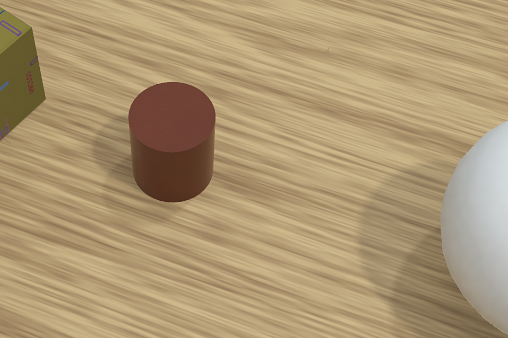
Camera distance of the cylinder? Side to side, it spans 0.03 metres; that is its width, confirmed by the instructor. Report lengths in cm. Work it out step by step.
Real size = 3.0 cm (as stated)
Opposite edges: (130, 142), (214, 142)
Apparent size = 214 - 130 = 84 px
Focal length ≈ 970 px
Distance from the camera = focal length × real size / apparent size = 970 × 3.0 / 84 = 34.6 cm
